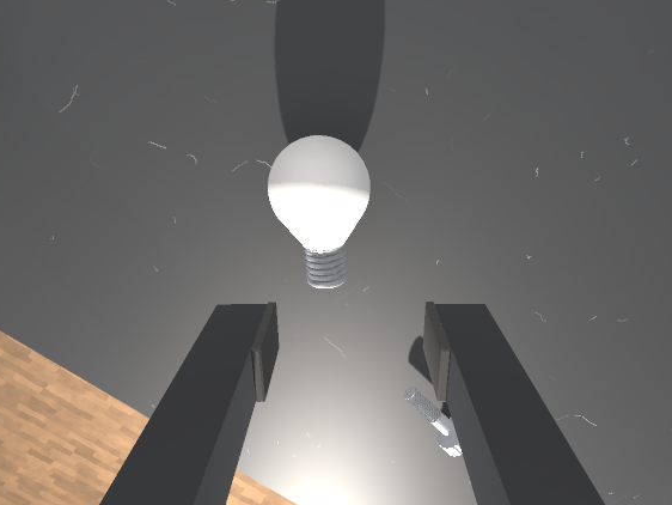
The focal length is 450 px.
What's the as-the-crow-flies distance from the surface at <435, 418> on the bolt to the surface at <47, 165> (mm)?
323 millimeters
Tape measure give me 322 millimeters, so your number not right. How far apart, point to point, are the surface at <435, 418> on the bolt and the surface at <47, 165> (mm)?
322 millimeters
